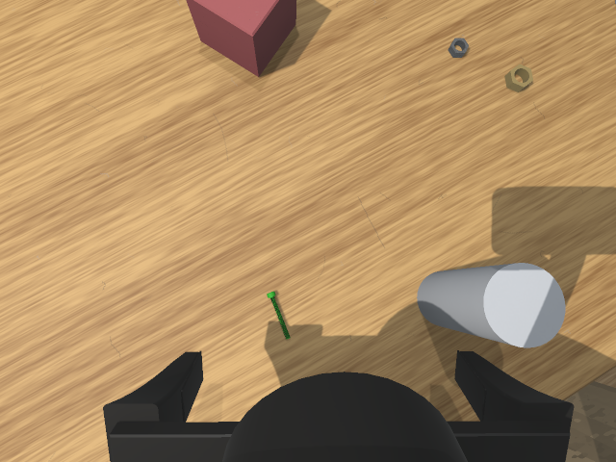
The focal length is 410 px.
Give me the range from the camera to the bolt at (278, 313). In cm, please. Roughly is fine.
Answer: approx. 22 centimetres
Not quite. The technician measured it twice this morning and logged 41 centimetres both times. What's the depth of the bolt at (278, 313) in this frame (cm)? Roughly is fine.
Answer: 41 centimetres
